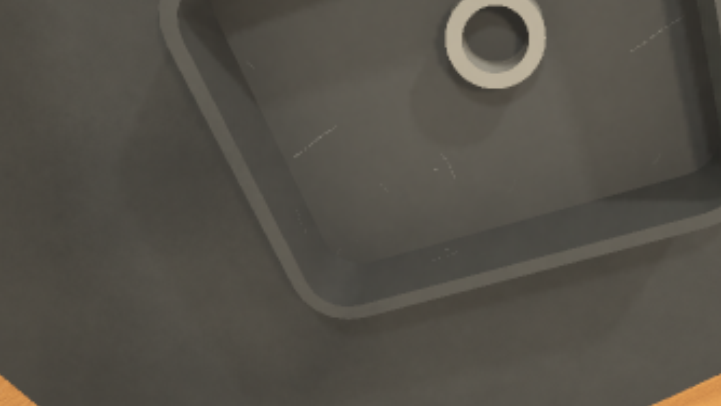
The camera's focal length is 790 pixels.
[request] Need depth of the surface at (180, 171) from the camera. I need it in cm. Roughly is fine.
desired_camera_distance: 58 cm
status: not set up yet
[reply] 46 cm
